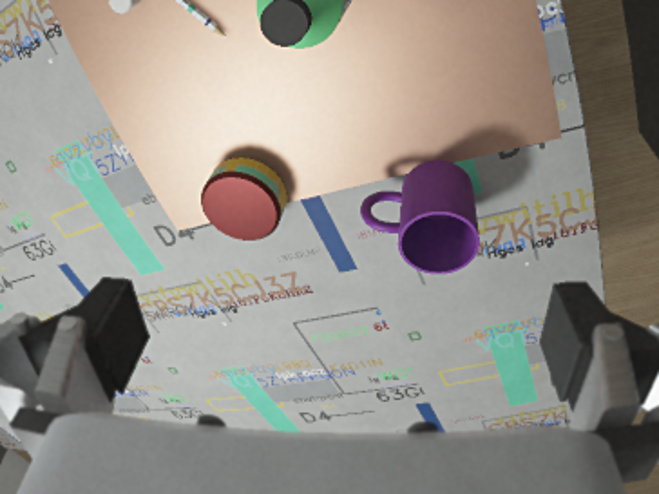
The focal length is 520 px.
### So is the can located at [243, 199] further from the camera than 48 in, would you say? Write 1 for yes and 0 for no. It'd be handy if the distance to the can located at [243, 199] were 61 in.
0.

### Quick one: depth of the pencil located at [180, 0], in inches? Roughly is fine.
16 in.

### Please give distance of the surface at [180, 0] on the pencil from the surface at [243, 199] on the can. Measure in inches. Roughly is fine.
8 in.

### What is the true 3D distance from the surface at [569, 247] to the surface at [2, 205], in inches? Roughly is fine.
29 in.

